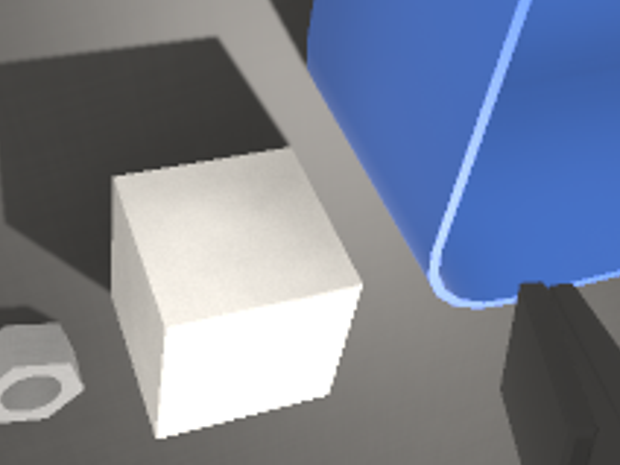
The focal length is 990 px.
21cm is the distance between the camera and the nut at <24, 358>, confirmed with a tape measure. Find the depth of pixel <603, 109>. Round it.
around 21cm
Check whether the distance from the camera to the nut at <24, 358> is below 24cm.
yes
